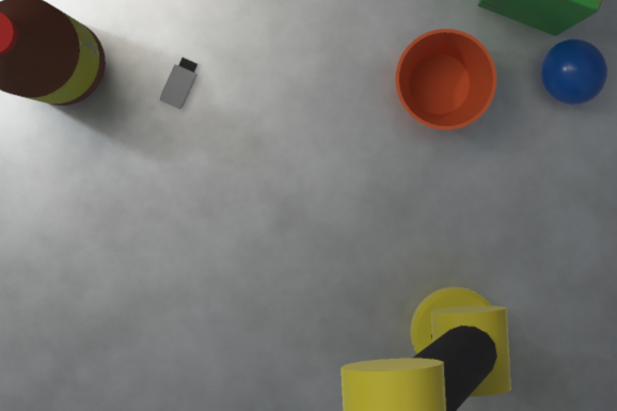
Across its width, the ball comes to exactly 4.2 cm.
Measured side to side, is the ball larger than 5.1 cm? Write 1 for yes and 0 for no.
0

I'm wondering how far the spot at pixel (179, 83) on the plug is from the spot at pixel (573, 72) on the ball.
25.6 cm

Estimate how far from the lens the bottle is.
89.1 cm

